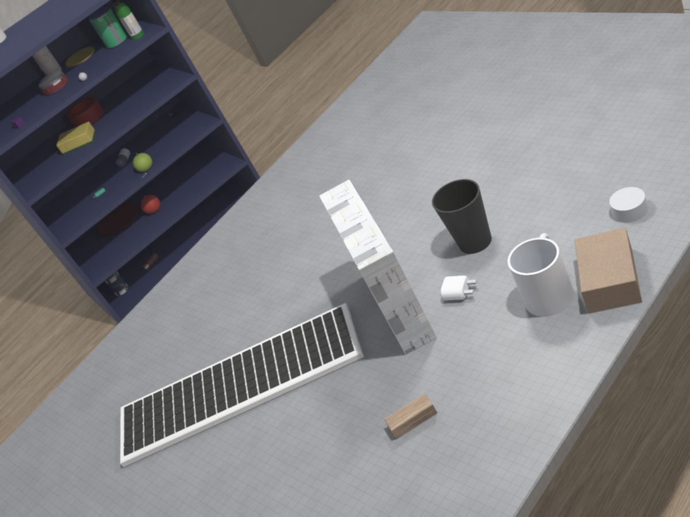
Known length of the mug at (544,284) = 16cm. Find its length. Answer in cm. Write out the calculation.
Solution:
True size = 16.0 cm (from the question)
There's nothing to calculate: the length is 16.0 cm.
